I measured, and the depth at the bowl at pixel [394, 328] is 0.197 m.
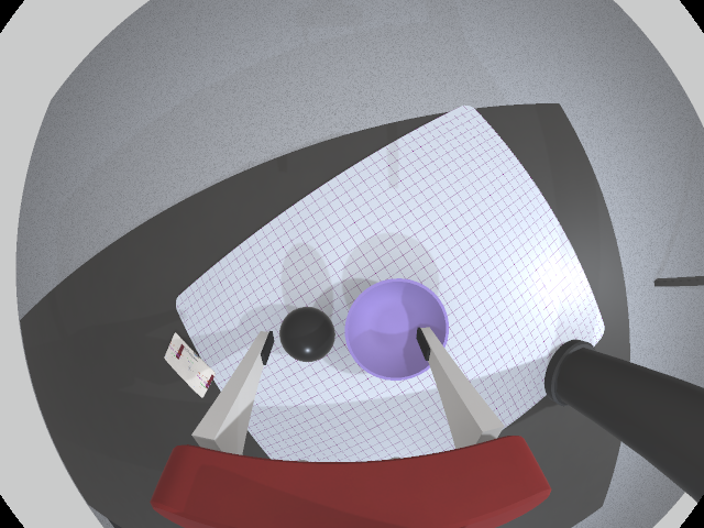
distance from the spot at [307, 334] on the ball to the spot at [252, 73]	1.005 m
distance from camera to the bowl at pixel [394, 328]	0.197 m
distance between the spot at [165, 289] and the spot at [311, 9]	1.258 m
